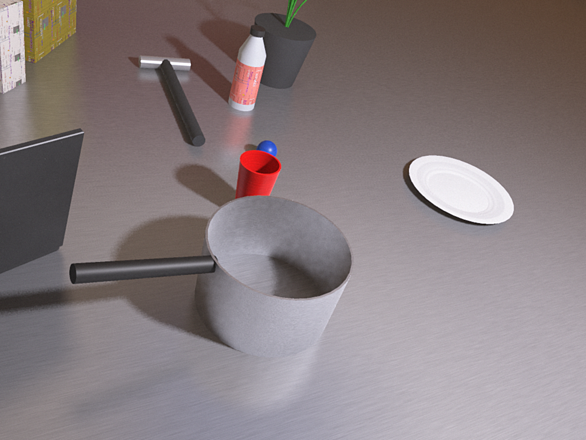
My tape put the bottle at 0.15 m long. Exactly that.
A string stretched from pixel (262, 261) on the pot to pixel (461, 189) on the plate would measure 0.44 m.
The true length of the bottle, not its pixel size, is 0.15 m.
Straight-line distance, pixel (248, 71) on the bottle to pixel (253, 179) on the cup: 0.31 m.
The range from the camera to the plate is 1.01 m.
